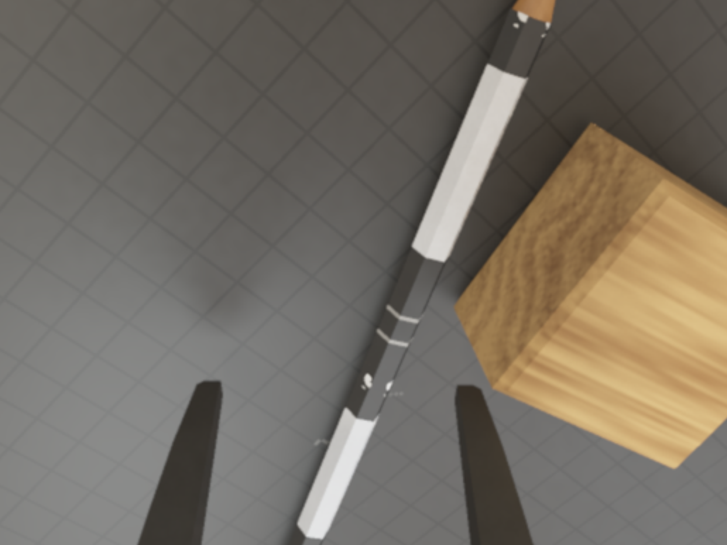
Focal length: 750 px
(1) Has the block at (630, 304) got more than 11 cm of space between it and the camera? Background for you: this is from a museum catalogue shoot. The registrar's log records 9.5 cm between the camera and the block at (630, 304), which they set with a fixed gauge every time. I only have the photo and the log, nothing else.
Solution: No.
